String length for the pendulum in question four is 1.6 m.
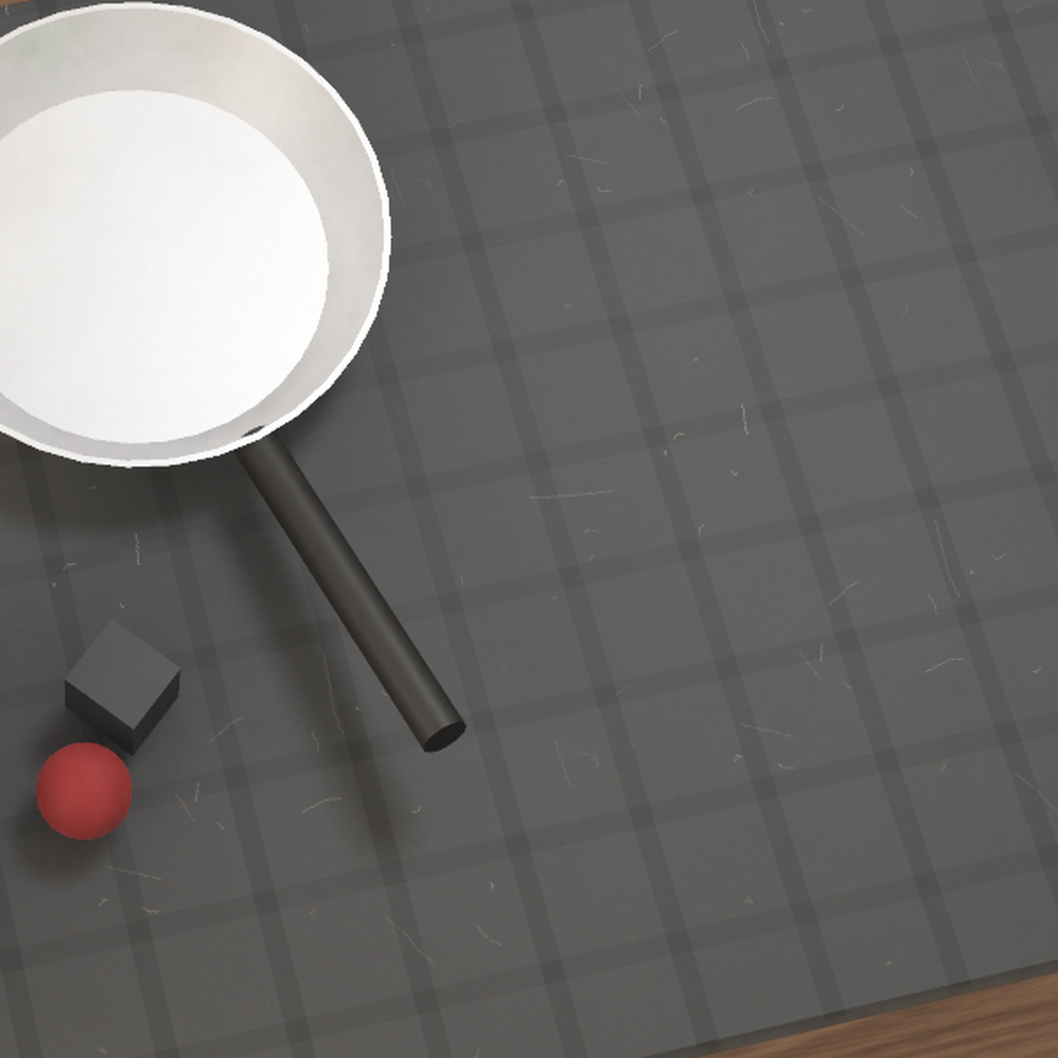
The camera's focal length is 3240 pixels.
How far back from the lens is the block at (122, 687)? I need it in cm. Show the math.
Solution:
Real size: about 4.4 cm
Edge pixels: (81, 656), (162, 716)
Size in pixels = sqrt((162 - 81)^2 + (716 - 656)^2) = 101 px
Depth = focal length * real size / size in pixels = 3240 * 4.4 / 101 = 141.1 cm
